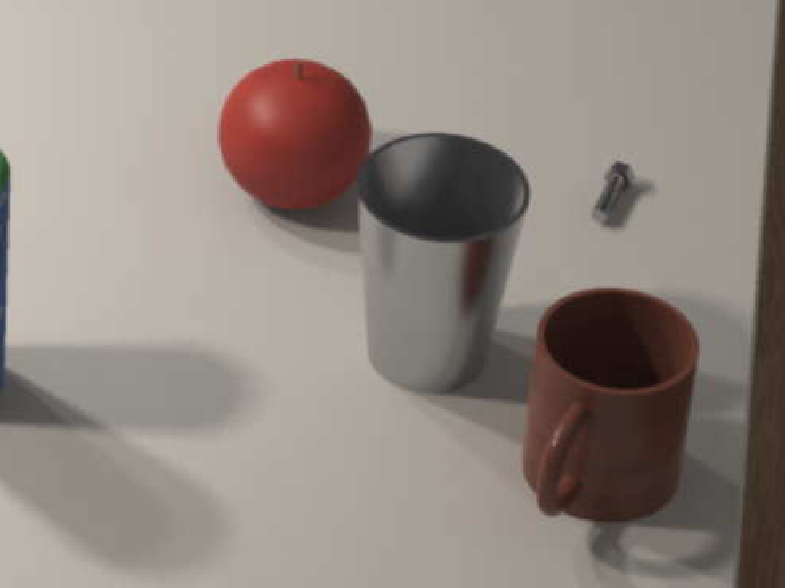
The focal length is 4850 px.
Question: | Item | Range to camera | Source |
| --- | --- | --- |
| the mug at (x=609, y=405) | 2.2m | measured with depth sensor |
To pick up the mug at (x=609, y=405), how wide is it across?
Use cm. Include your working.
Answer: Distance ≈ 220.0 cm (from the question)
Edges: (530, 395), (689, 415)
Apparent span = √((689 − 530)² + (415 − 395)²) = 160 px
Actual span = distance × apparent span ÷ focal length = 220.0 × 160 ÷ 4850 = 7.3 cm
